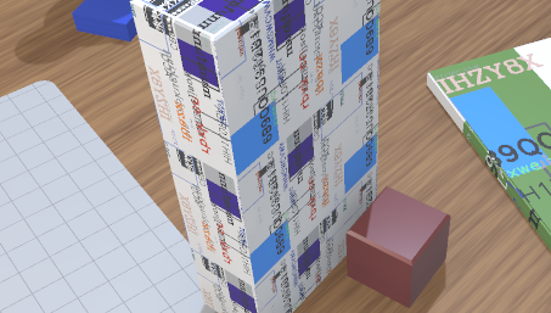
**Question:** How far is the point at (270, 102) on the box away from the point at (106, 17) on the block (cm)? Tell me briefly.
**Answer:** About 27.7 cm.

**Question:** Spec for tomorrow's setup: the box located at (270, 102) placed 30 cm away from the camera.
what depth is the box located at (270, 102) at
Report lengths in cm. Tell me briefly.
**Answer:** Looks like 29.1 cm.

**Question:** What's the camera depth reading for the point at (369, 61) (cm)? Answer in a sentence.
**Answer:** It's roughly 33.6 cm from the lens.

